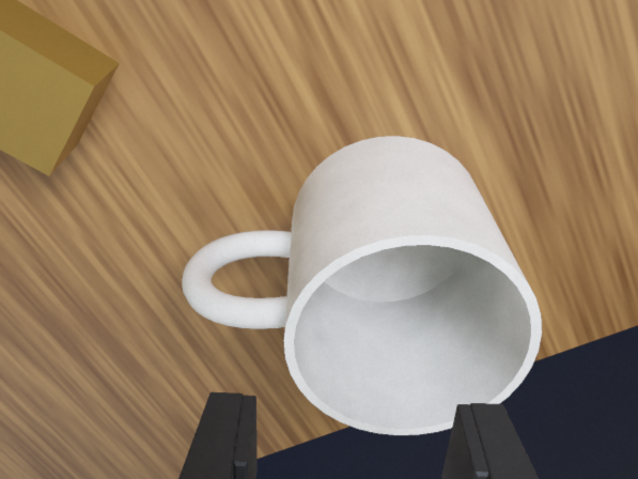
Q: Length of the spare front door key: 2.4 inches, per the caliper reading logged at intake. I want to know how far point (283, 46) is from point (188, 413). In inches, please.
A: 7.4 inches
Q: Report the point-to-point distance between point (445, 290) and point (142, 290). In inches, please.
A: 5.1 inches
